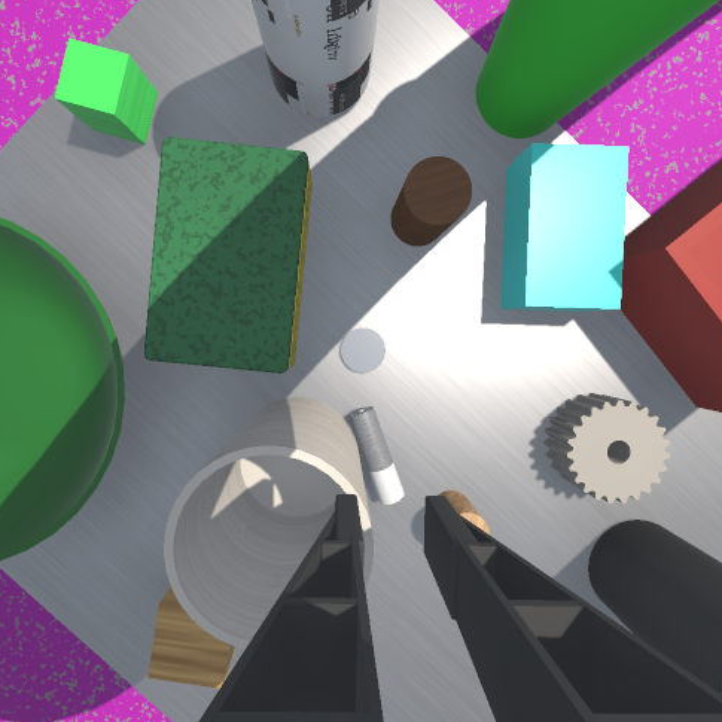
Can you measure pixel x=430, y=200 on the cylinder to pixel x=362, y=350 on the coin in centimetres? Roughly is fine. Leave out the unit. 8
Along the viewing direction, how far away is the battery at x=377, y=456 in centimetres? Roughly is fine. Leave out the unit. 20
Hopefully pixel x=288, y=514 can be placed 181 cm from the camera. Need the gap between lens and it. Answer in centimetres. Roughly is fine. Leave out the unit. 21
